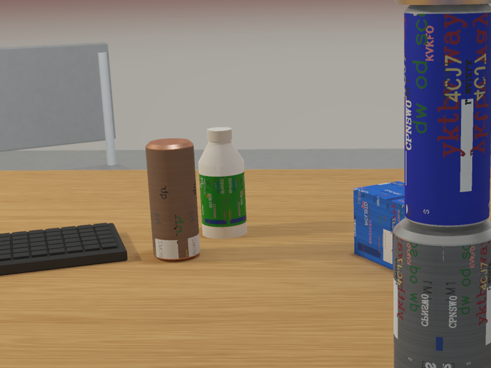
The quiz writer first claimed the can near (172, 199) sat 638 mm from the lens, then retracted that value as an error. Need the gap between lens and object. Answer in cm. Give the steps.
Physical size ≈ 5.2 cm
Opposite edges: (149, 201), (196, 198)
Size in the image = √((196 - 149)² + (201 - 198)²) = 47 px
Focal length ≈ 900 px
Depth = focal length · physical size / size in the image = 900 · 5.2 / 47 = 99.6 cm
